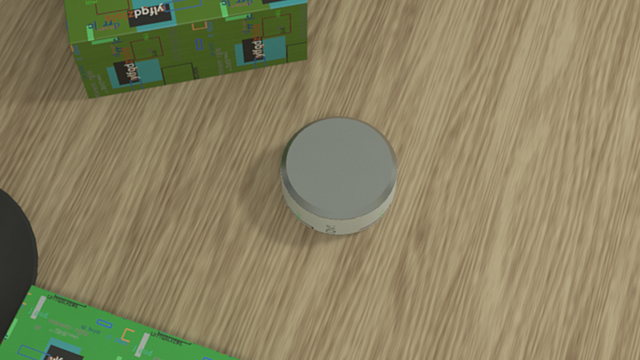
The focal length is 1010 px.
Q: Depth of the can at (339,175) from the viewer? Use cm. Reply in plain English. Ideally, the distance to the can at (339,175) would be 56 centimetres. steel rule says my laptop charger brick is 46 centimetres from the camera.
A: The camera is separated from the can at (339,175) by 72.9 centimetres.
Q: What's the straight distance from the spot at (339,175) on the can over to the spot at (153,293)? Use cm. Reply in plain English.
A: Measured in 3D, the distance from the spot at (339,175) on the can to the spot at (153,293) is 15.7 centimetres.
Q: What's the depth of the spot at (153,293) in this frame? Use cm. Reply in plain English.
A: The spot at (153,293) sits 72.3 centimetres from the camera.
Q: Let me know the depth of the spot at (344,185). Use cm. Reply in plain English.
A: The camera depth at the spot at (344,185) is 72.5 centimetres.
